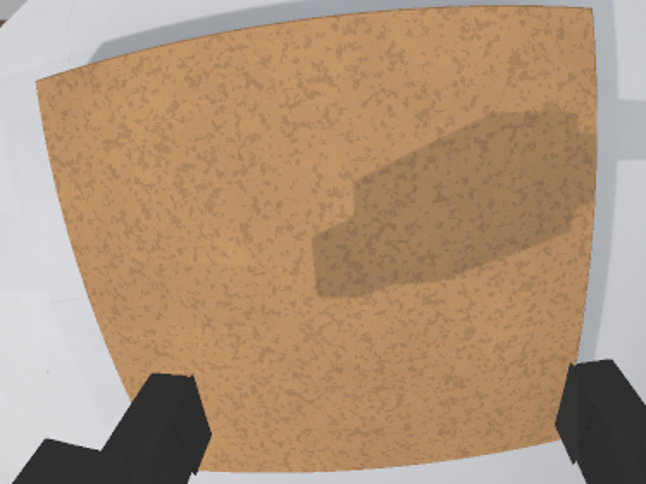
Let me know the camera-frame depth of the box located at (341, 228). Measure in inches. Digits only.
6.3
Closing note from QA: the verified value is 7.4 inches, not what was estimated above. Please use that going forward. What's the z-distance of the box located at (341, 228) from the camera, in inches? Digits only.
7.4
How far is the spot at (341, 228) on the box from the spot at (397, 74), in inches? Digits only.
2.6
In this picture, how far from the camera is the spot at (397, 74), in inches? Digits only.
6.4
